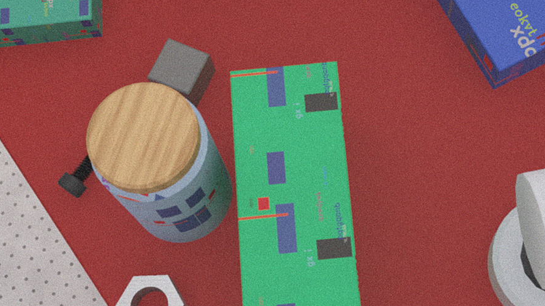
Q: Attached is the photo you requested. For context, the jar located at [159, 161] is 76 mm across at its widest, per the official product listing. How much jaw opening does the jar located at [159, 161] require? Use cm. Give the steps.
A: Real size: about 7.6 cm, as given
So the width is 7.6 cm.
